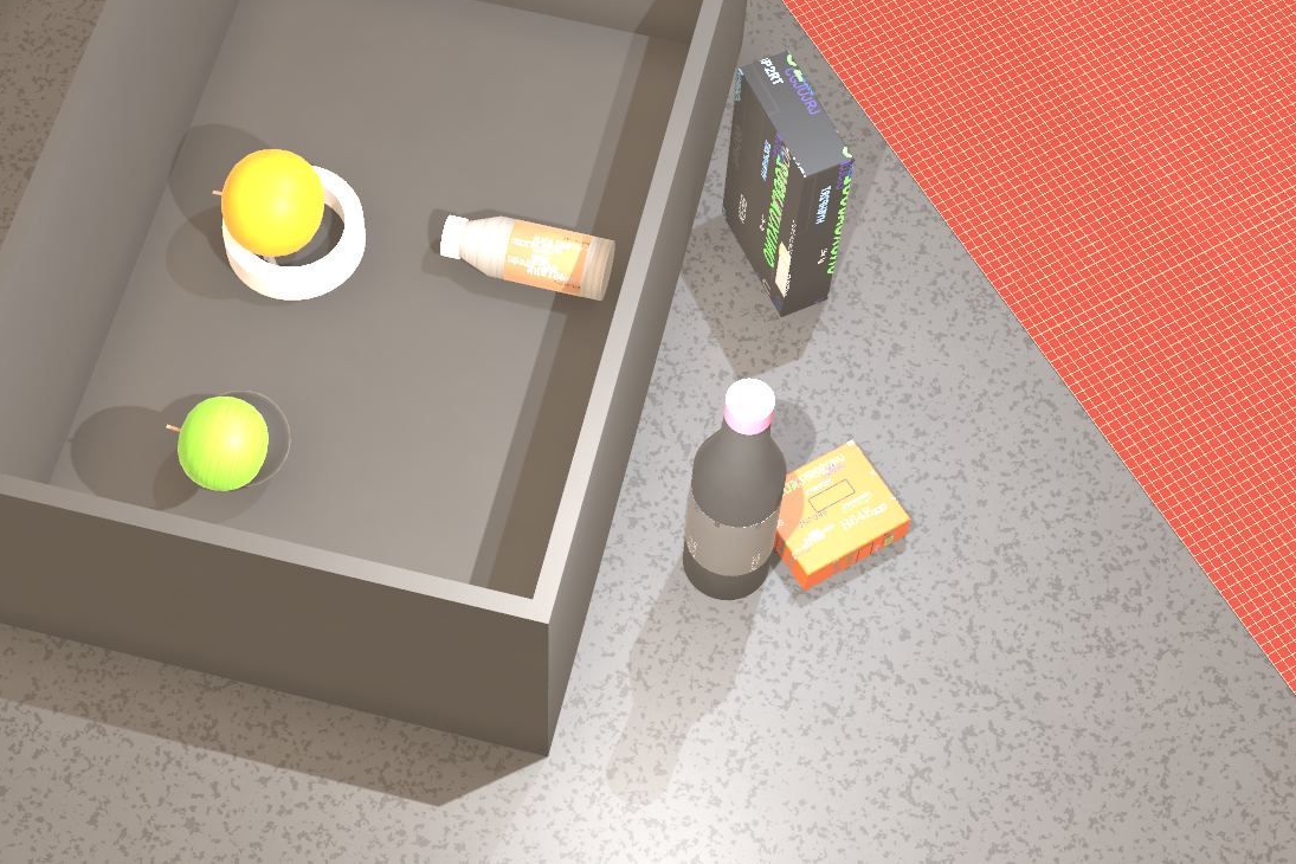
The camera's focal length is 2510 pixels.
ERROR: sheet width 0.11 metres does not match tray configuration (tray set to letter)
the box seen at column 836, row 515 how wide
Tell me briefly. Around 0.09 metres across.
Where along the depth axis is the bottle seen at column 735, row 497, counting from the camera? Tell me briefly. It's 1.58 metres away.
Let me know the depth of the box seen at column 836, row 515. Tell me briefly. I'd estimate 1.71 metres.
